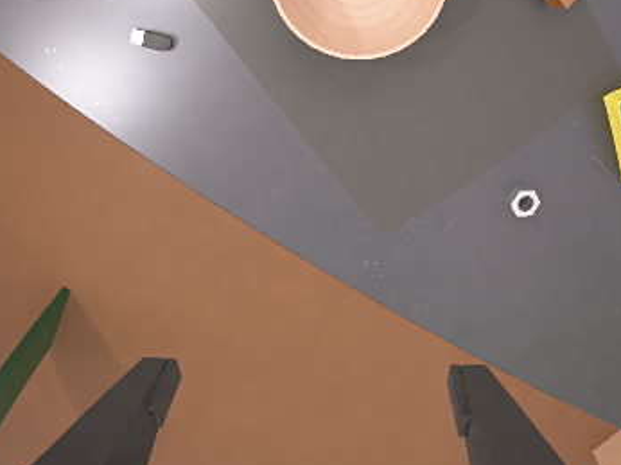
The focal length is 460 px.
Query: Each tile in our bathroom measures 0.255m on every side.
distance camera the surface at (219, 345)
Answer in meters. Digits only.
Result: 1.467
